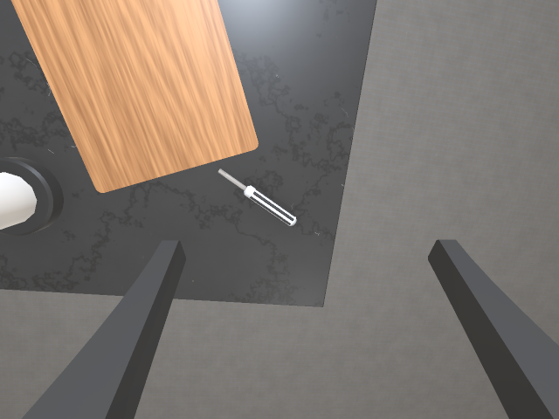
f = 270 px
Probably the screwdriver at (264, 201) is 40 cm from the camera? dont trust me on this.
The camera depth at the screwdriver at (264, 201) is 34 cm.
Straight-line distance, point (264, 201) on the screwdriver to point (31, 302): 123 cm.
